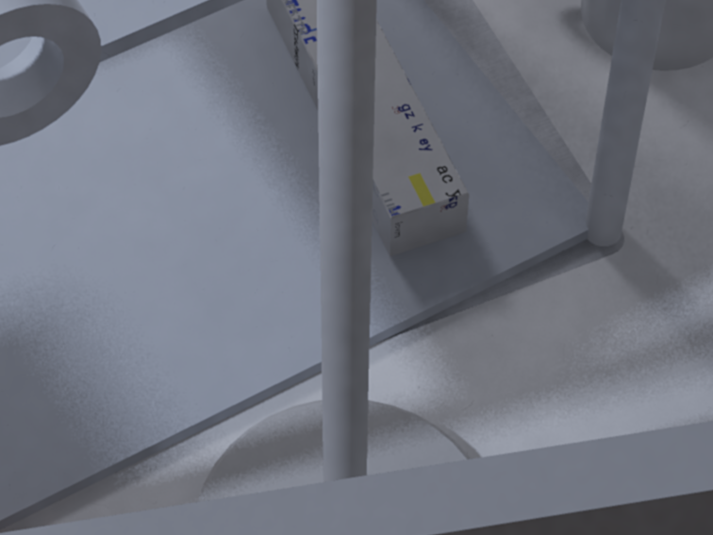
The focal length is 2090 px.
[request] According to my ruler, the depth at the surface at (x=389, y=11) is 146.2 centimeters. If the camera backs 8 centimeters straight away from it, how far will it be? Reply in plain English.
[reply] That comes to 154.2 centimeters.
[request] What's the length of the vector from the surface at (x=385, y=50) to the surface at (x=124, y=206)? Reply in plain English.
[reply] 20.1 centimeters
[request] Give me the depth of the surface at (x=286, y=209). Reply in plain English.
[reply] The depth is 136.3 centimeters.
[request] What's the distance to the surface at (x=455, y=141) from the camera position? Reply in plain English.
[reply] The camera is 139.7 centimeters from the surface at (x=455, y=141).
